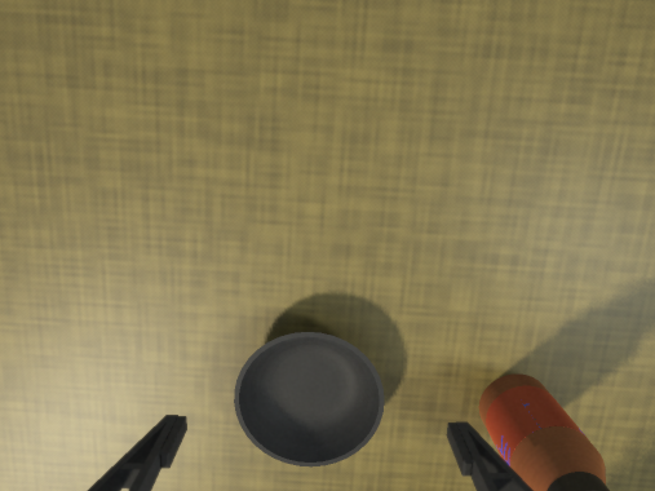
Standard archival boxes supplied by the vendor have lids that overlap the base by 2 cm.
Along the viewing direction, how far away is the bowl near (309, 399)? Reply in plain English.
31.3 cm, roughly.
